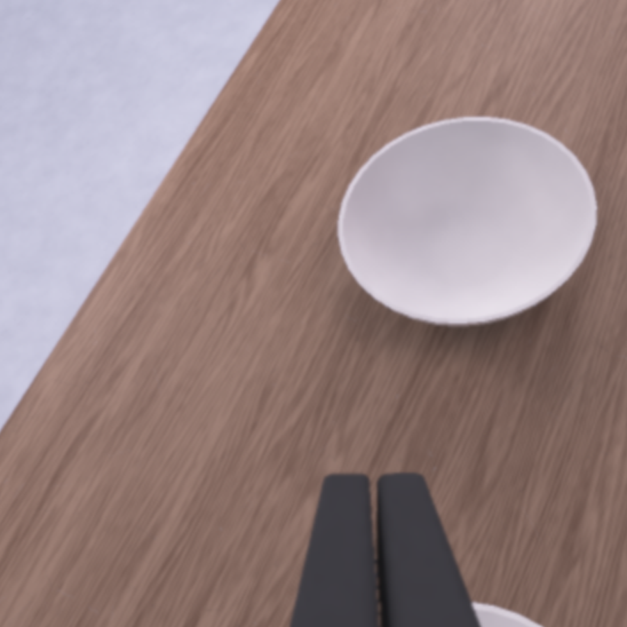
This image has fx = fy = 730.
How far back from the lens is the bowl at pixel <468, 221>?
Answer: 50.8 centimetres.
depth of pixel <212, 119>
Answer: 62.5 centimetres.
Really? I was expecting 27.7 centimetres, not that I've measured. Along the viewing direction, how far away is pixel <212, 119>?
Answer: 62.5 centimetres.
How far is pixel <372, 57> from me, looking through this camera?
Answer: 61.8 centimetres.
